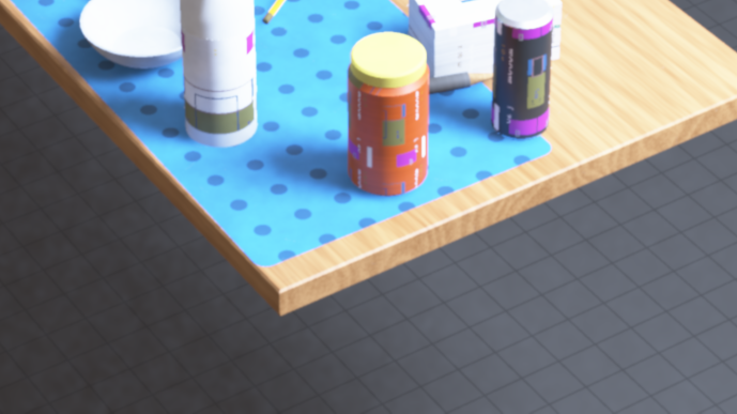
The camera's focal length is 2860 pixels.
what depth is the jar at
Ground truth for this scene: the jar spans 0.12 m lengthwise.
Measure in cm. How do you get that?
Actual size = 12.0 cm (given)
Opposite edges: (387, 33), (387, 195)
Size in pixels = 195 - 33 = 162 px
Distance from the camera = focal length × actual size / size in pixels = 2860 × 12.0 / 162 = 211.9 cm
